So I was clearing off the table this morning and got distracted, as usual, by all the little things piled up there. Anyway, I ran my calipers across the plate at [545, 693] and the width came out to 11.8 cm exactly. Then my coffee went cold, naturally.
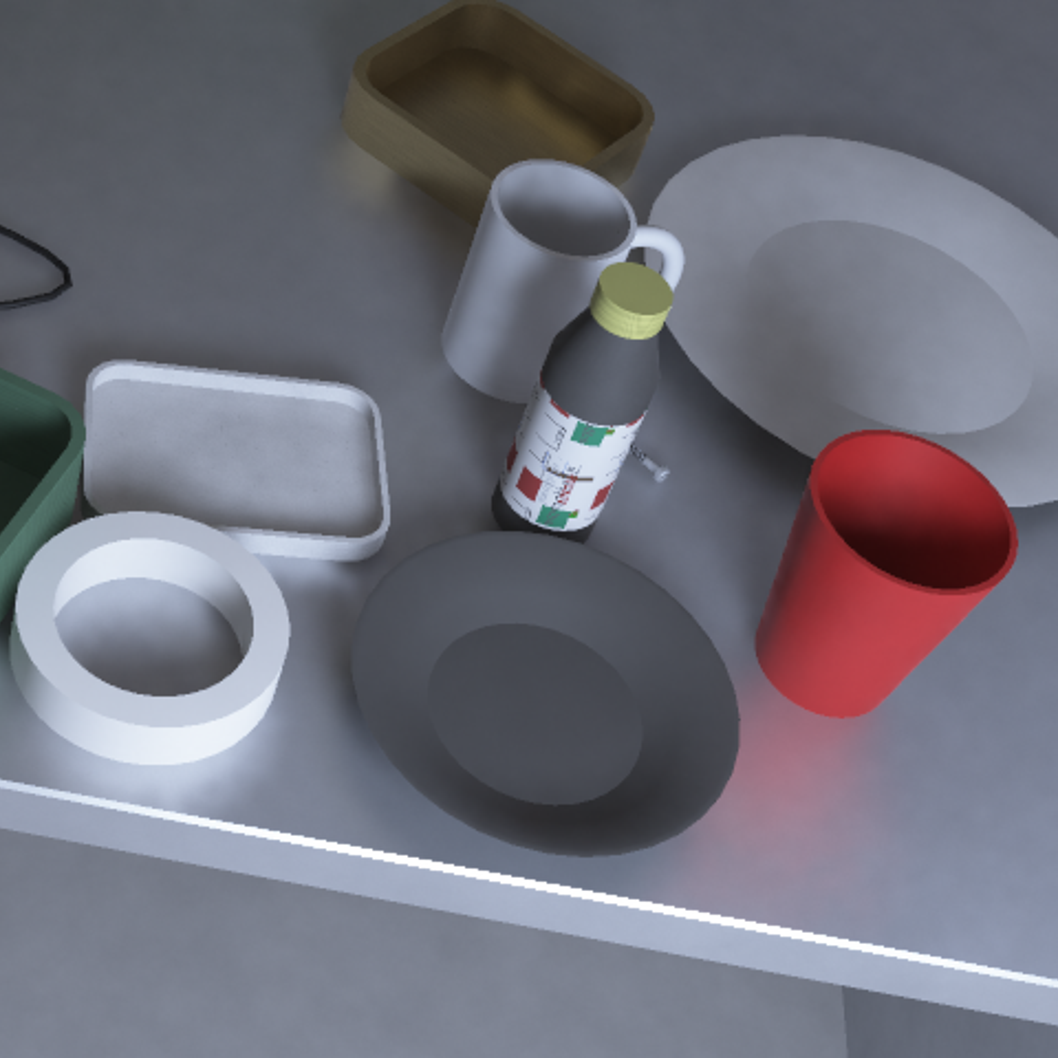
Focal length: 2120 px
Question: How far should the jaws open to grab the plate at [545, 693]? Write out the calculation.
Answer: True span = 11.8 cm (your figure)
Answer: 11.8 cm
